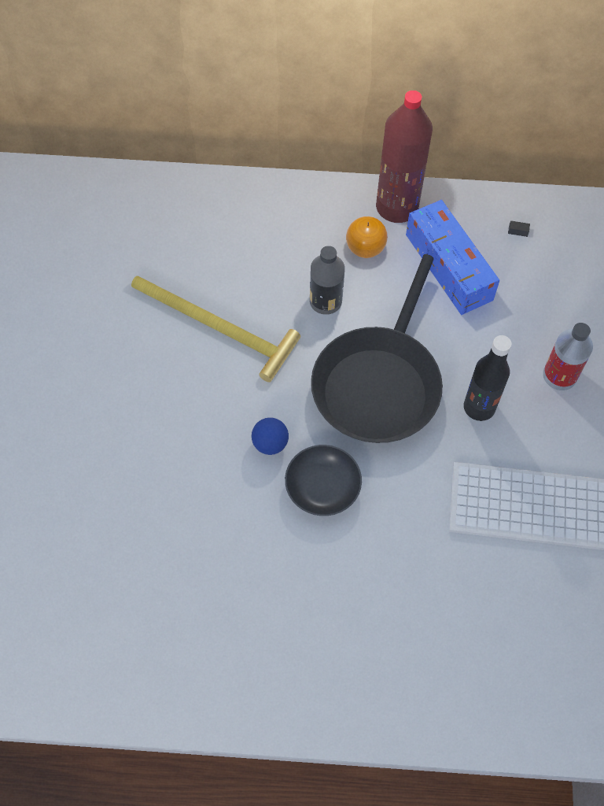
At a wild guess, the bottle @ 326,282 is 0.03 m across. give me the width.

I'd say 0.06 m.

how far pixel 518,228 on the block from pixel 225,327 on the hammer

0.63 m or so.

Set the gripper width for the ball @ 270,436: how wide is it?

Roughly 0.06 m.

